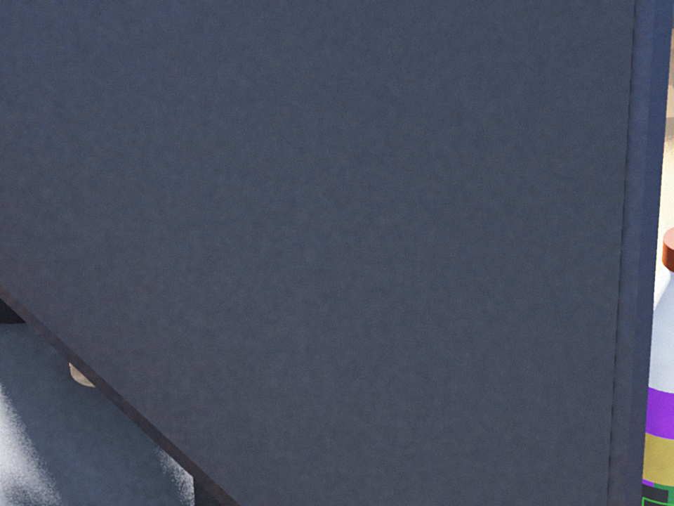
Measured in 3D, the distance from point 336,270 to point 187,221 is 12.8 cm.
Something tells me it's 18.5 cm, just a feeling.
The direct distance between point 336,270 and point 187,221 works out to 12.8 cm.
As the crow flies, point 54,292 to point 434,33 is 44 cm.
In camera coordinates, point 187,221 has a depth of 103 cm.
